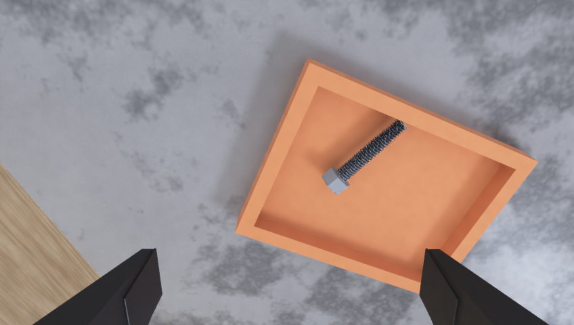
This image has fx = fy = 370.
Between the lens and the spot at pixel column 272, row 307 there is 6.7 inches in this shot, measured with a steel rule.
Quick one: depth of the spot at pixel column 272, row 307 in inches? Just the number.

6.7

